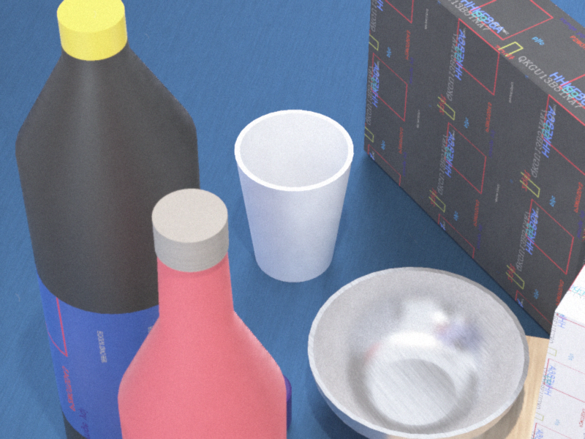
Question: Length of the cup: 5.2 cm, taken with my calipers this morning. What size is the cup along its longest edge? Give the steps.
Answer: Real size ≈ 5.2 cm (as stated)
Answer: 5.2 cm
